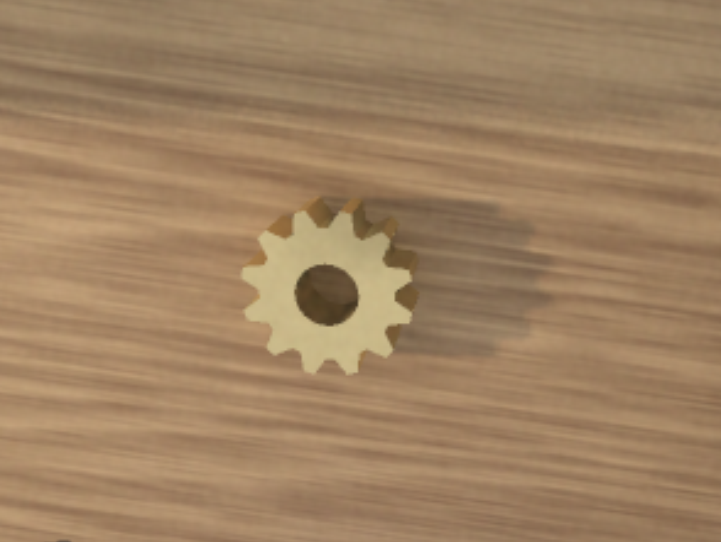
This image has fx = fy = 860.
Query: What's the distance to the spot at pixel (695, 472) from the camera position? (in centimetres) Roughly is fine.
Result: 21
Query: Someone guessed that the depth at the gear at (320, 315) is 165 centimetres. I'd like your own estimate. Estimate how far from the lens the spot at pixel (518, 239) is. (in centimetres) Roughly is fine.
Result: 20
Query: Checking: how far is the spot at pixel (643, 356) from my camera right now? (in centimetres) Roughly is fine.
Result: 20
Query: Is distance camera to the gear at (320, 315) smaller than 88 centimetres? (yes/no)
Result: yes
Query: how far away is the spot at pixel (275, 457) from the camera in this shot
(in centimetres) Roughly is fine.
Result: 23
